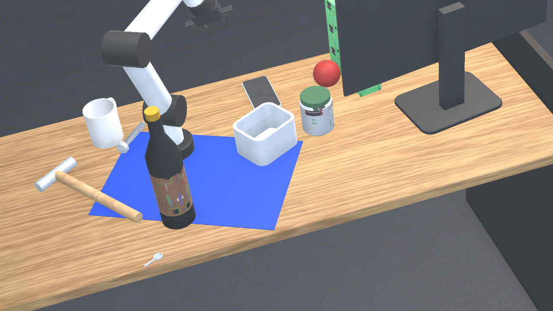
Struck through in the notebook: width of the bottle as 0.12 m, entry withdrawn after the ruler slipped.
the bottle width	0.07 m
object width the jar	0.08 m
